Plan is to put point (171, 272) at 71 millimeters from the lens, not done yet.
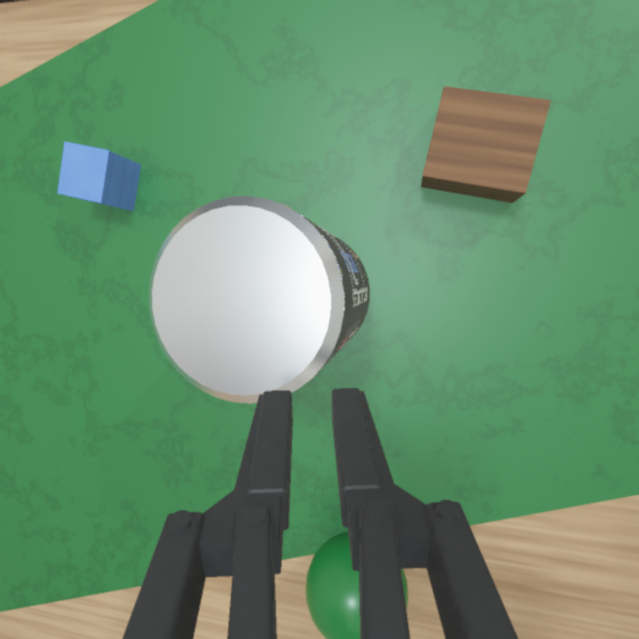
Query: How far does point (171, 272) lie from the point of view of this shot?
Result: 149 millimeters
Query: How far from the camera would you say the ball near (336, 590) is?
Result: 211 millimeters
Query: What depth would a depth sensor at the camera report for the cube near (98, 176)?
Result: 241 millimeters
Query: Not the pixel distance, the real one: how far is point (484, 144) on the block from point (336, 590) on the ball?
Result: 232 millimeters
